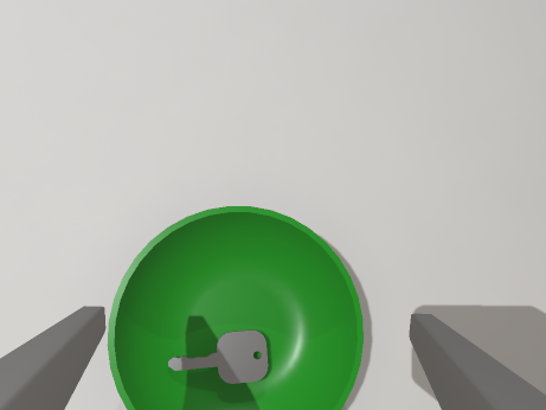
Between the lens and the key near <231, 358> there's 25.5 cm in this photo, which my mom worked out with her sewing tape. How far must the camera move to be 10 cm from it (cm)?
15.5
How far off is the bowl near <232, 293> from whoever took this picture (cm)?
26.7
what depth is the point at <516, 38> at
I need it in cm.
31.9
